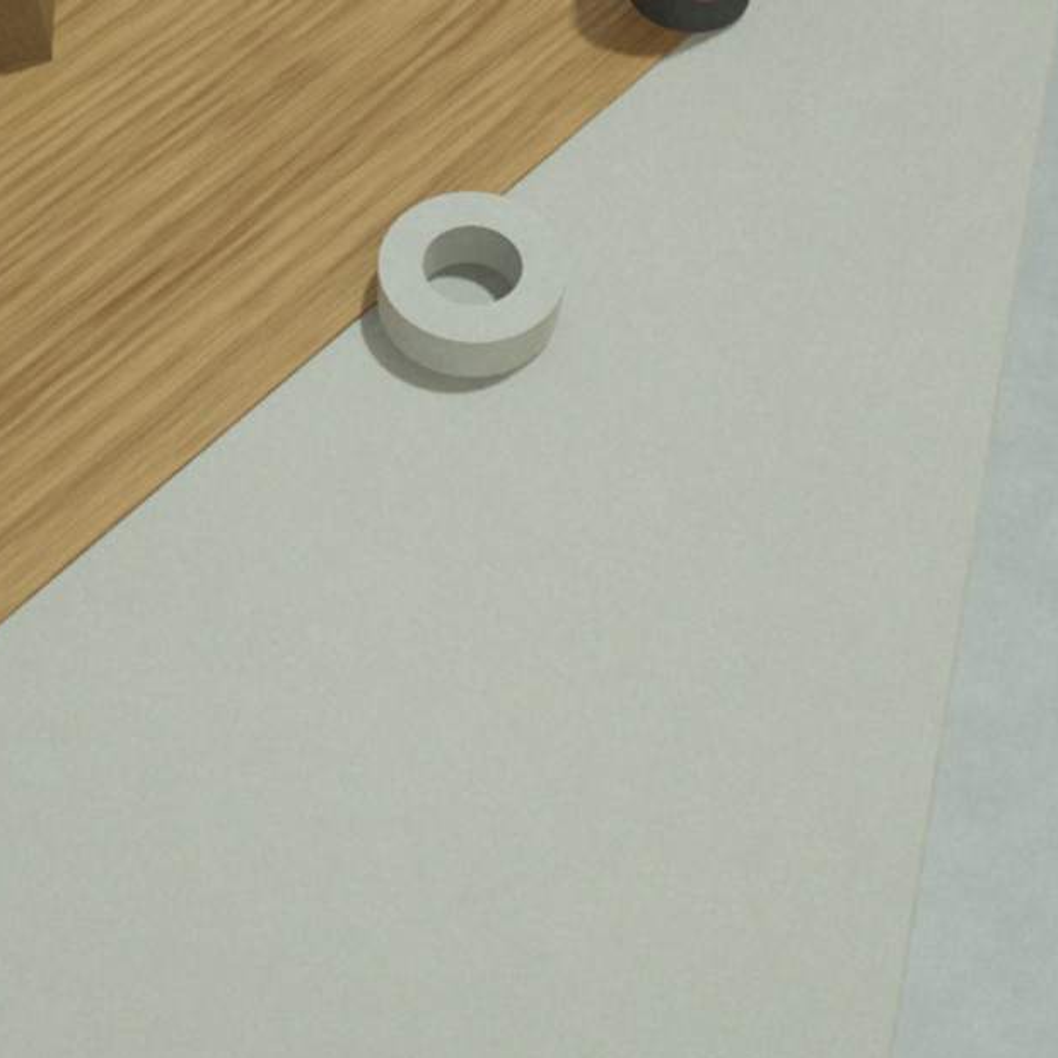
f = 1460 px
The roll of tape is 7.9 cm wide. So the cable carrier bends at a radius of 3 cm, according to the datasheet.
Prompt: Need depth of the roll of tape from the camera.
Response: 64.5 cm

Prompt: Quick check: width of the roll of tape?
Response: 7.9 cm

